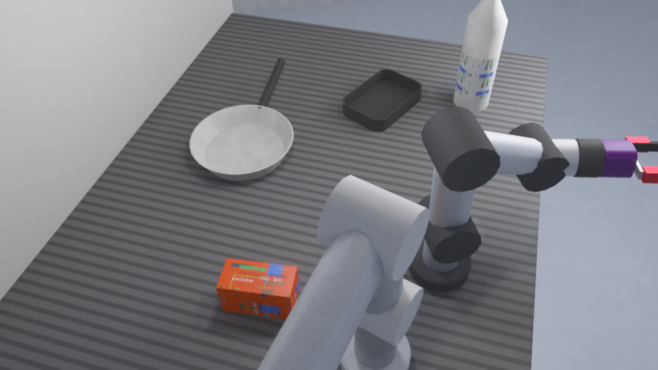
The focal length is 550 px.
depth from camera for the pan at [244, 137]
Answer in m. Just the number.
1.33
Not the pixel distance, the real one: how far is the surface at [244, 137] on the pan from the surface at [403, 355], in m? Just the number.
0.667
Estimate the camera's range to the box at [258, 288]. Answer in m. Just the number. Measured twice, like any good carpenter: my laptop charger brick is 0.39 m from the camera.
0.951
